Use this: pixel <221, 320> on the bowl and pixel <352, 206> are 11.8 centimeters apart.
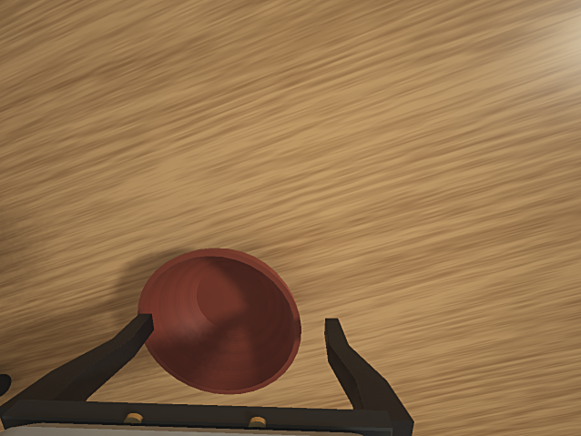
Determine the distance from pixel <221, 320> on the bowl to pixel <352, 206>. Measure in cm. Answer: I get 11.8 centimeters.
